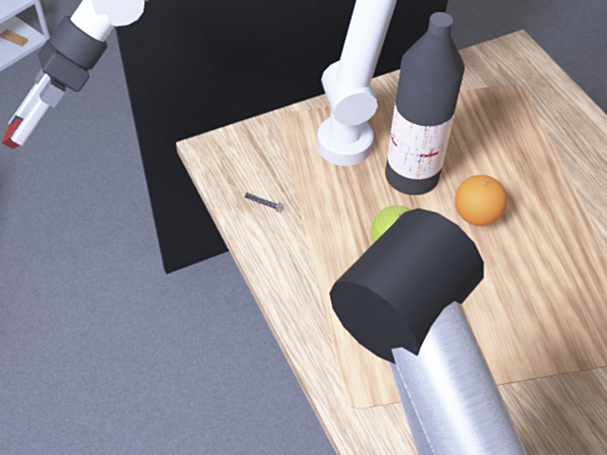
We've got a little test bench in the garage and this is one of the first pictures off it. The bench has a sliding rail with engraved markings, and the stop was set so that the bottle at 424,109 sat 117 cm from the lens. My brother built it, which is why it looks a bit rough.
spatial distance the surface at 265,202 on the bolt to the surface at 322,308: 21 cm
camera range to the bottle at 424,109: 117 cm
